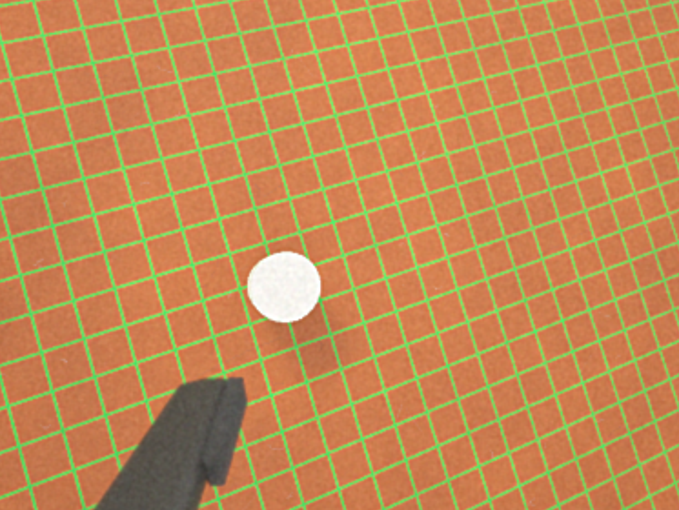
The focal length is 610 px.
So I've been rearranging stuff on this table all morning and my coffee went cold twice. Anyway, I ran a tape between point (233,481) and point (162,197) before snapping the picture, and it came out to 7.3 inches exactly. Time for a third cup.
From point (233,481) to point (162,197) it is 7.3 inches.
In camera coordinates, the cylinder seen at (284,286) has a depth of 14 inches.
